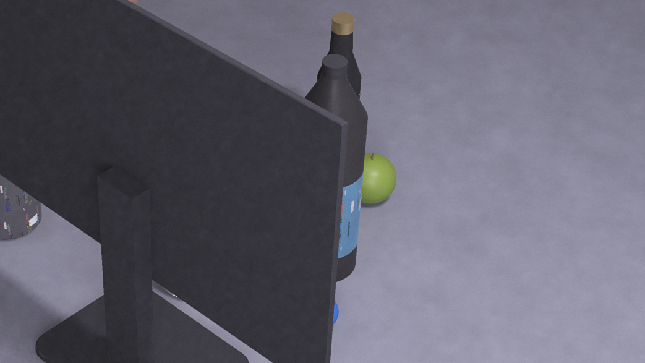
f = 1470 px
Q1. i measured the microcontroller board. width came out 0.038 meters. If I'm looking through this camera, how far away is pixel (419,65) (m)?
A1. 2.27

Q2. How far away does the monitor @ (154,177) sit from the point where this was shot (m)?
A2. 1.55

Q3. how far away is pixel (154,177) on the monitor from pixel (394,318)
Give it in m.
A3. 0.42

